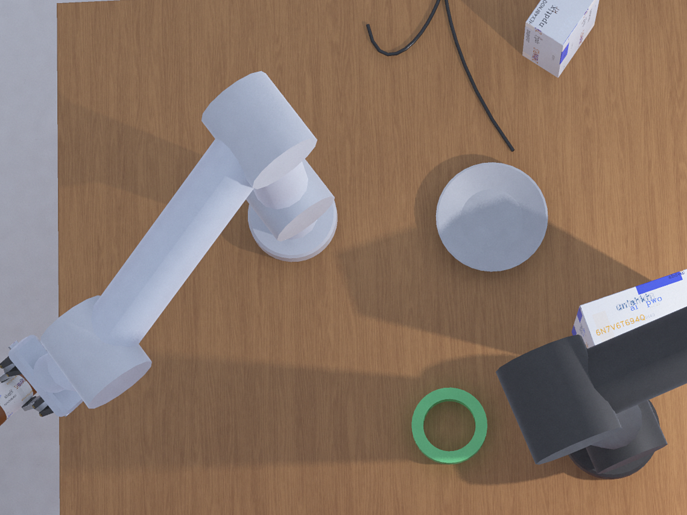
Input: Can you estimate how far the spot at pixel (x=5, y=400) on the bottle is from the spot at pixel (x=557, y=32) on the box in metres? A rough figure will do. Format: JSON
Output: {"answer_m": 0.9}
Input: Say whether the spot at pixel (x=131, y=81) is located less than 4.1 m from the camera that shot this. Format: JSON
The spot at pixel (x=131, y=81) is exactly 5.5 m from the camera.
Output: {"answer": false}
